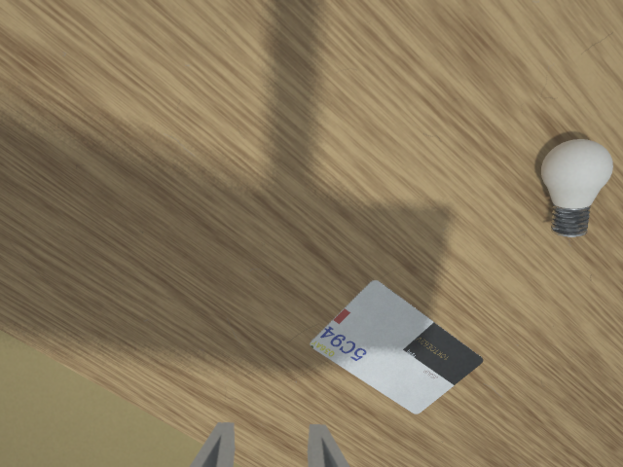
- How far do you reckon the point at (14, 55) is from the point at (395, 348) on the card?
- Around 231mm
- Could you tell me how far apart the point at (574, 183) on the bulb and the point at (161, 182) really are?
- Around 178mm
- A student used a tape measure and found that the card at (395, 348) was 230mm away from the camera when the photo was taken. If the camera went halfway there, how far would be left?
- 115mm
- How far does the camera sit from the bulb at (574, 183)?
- Around 174mm
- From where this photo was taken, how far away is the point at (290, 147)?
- Around 181mm
